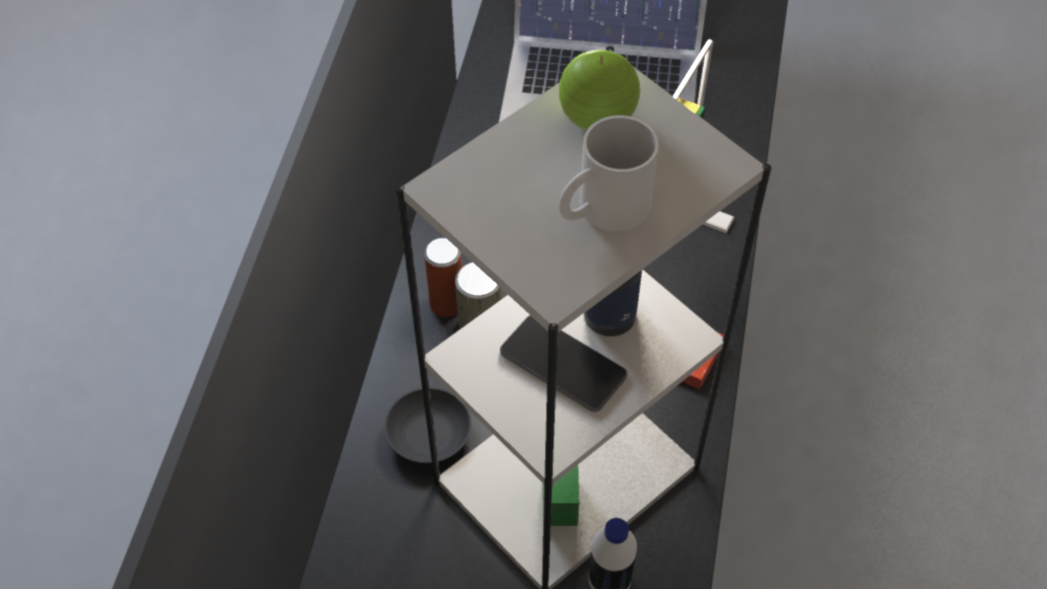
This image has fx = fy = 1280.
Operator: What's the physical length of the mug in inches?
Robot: around 4.2 in
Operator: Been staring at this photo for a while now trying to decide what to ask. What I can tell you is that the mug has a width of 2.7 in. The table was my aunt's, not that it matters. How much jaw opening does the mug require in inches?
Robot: 2.7 in
